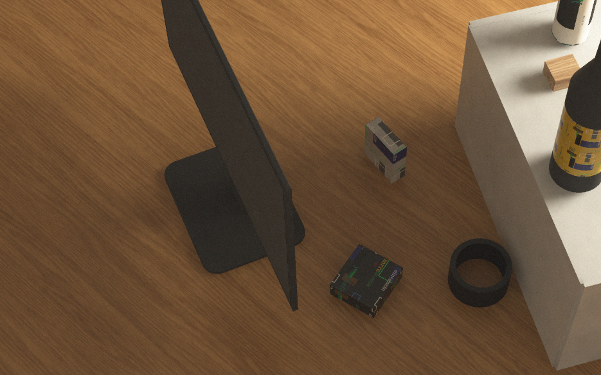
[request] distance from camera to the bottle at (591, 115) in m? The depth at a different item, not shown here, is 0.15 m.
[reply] about 1.64 m
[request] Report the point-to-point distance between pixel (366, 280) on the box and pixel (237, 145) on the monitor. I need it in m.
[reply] about 0.31 m
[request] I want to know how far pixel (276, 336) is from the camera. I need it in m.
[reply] about 1.97 m
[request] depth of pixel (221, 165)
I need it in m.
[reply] about 2.13 m
